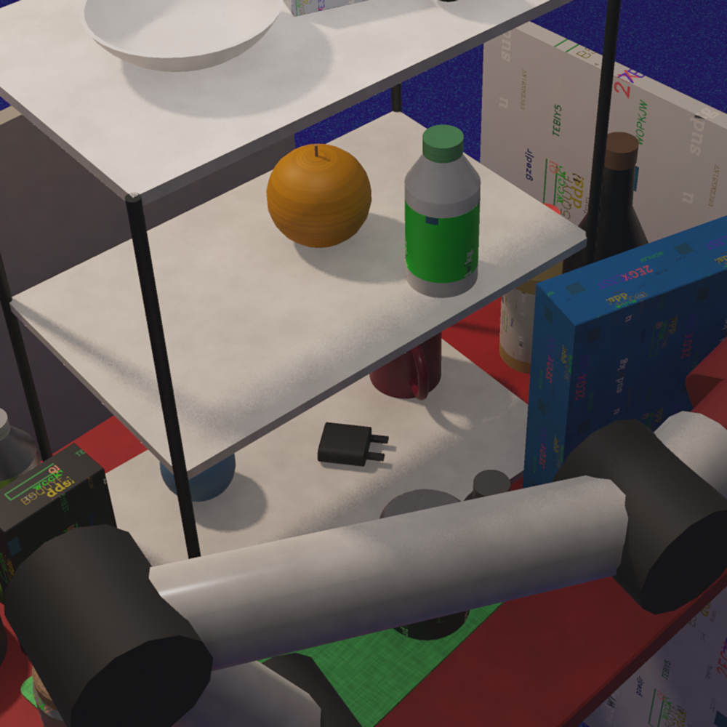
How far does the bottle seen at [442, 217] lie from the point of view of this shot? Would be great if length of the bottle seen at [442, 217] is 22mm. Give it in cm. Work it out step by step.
Real size ≈ 13.7 cm
Edges: (442, 125), (442, 297)
Size in the image = 297 − 125 = 172 px
Focal length ≈ 1460 px
Distance = focal length × real size ÷ size in the image = 1460 × 13.7 ÷ 172 = 116.3 cm
